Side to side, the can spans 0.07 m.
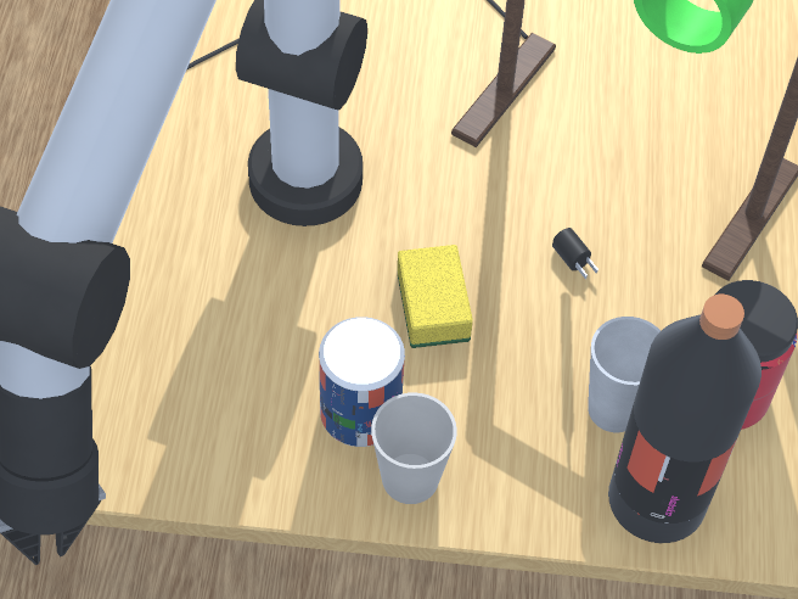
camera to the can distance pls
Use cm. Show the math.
True size ≈ 7.0 cm (your figure)
Opposite edges: (320, 381), (402, 381)
Size in the image = 402 − 320 = 82 px
Focal length ≈ 1680 px
Distance = focal length × true size / size in the image = 1680 × 7.0 / 82 = 143.4 cm
